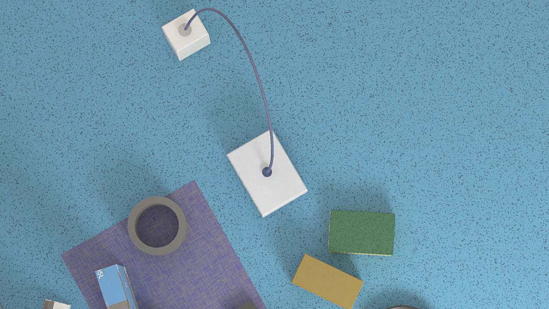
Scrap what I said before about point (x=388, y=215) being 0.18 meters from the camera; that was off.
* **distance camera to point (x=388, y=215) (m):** 2.85
